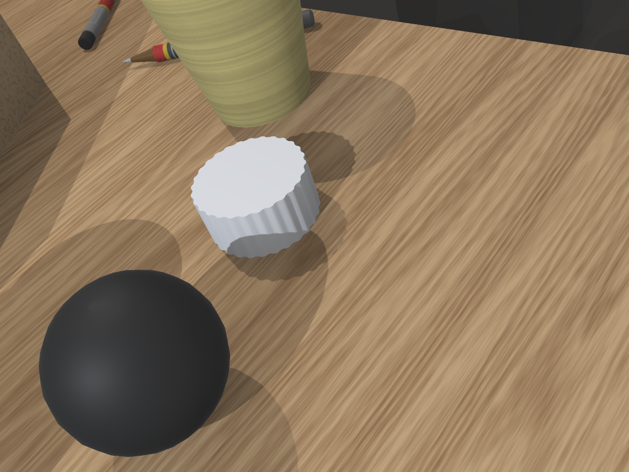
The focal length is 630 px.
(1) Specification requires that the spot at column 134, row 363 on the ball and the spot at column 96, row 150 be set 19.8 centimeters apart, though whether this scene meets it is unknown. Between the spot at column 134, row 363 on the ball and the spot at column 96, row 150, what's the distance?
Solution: The distance is about 20.7 centimeters.
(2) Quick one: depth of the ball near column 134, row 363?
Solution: It's about 16.8 centimeters away.
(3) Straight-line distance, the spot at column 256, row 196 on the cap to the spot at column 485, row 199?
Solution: roughly 8.9 centimeters
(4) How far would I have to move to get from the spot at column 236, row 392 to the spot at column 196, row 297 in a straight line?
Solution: About 4.2 centimeters.
